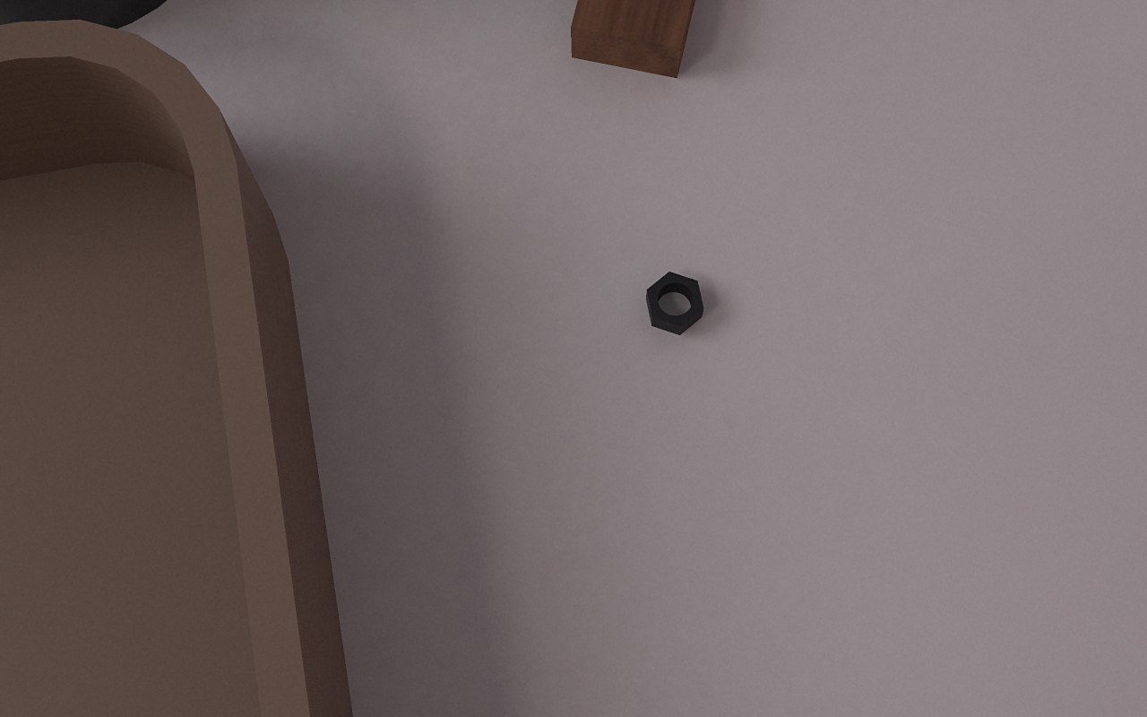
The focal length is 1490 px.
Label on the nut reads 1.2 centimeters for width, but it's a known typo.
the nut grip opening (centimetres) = 1
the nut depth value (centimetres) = 27.8
